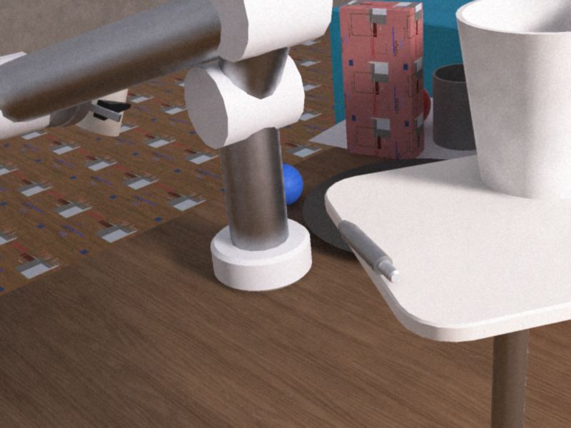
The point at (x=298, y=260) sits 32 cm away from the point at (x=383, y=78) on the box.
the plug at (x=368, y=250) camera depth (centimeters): 34.2
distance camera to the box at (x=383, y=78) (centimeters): 99.8
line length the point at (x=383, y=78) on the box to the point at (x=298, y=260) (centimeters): 32
